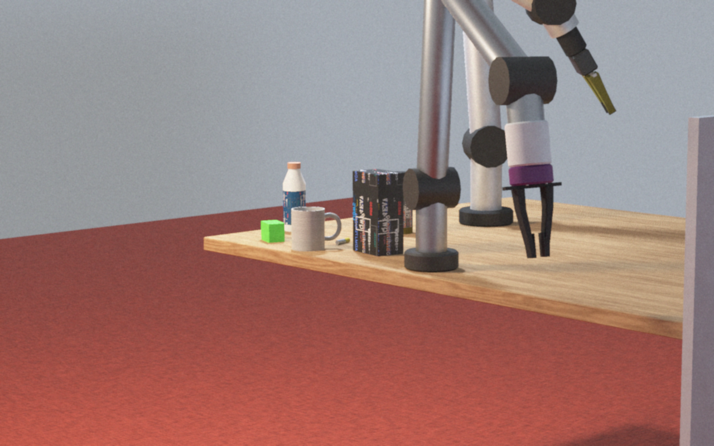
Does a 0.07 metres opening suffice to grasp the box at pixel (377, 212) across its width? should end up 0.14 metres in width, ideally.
no
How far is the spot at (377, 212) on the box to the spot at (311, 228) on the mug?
around 0.16 metres
